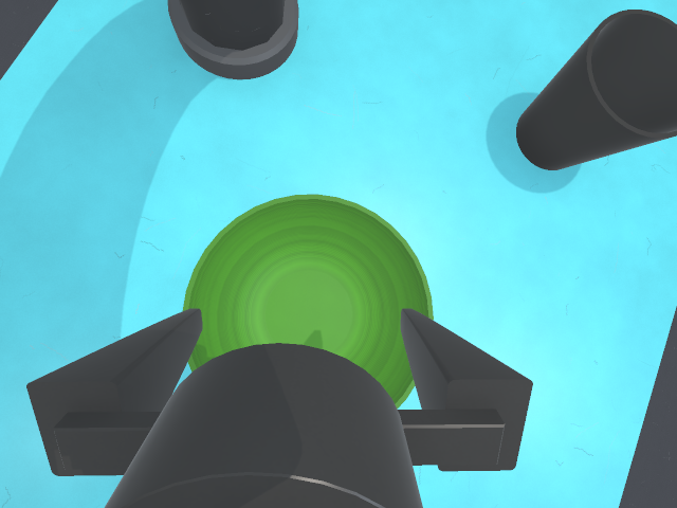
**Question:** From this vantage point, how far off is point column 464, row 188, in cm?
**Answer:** 28.6 centimetres

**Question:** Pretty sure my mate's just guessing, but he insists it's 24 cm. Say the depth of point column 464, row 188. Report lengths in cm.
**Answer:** 28.6 centimetres

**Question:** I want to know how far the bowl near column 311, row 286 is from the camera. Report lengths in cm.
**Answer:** 25.6 centimetres

